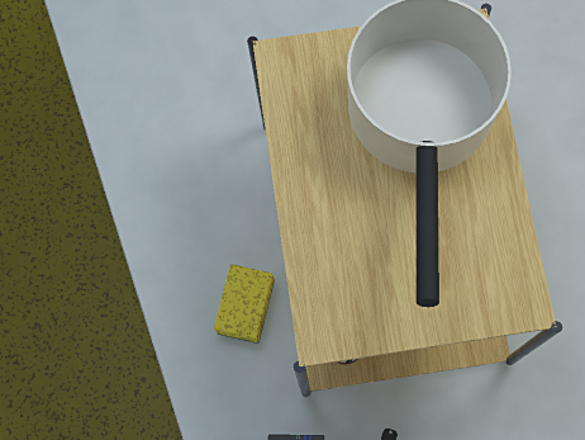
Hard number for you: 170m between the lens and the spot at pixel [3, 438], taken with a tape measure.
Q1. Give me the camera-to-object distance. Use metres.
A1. About 1.997m, going by the photo. Is 170m a typo?

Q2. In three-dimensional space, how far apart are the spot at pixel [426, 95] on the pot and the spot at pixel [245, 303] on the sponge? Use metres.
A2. 0.379m

